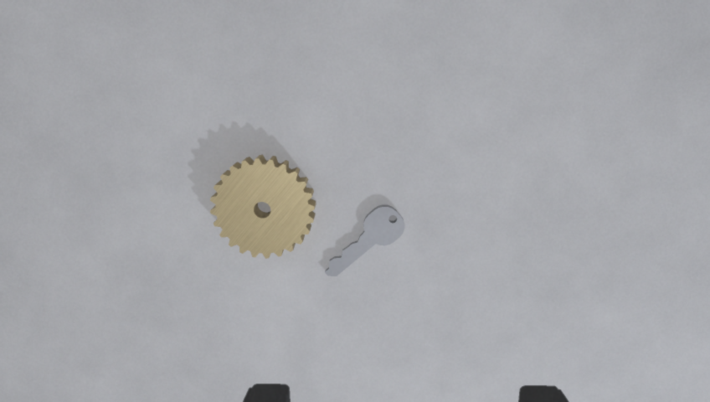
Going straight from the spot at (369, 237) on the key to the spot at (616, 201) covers 11.9 centimeters.
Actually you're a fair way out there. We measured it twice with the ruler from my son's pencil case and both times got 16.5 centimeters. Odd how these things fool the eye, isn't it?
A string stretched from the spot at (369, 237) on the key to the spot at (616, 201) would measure 16.5 centimeters.
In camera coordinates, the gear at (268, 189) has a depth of 30.8 centimeters.
